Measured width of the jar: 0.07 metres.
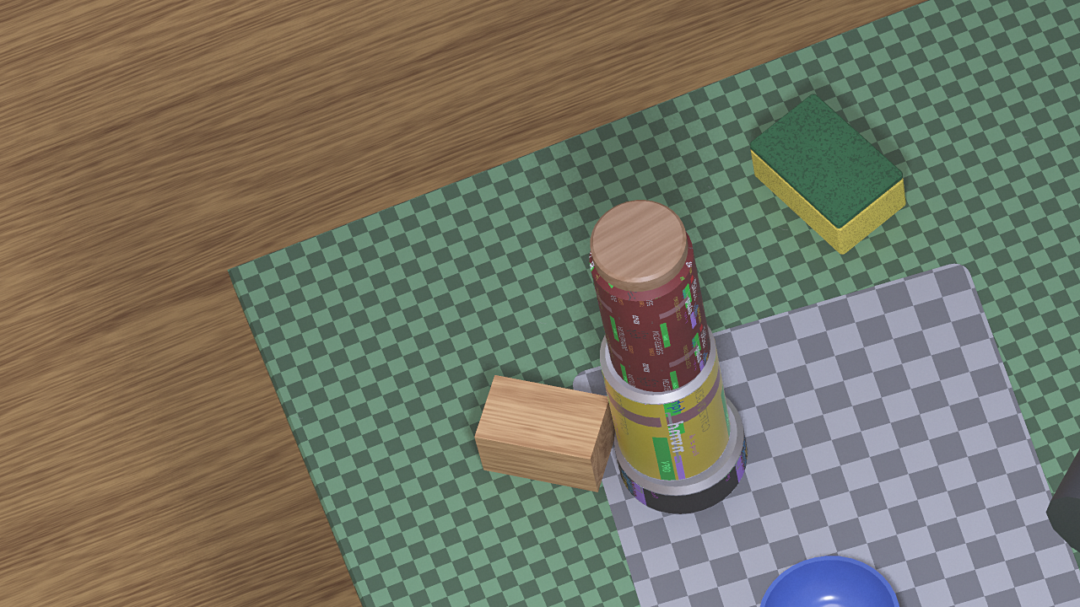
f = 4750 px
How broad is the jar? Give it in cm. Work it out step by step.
True size ~ 7.0 cm (your figure)
So the width is 7.0 cm.
